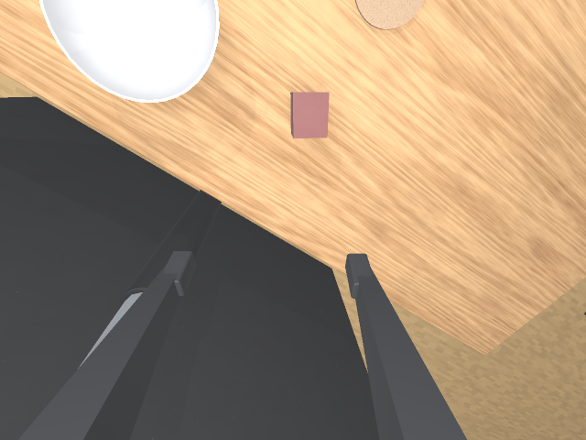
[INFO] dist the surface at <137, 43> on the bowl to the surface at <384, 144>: 364 mm
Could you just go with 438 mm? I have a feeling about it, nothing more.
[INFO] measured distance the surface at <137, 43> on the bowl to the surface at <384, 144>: 364 mm
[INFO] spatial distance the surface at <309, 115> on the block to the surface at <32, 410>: 557 mm
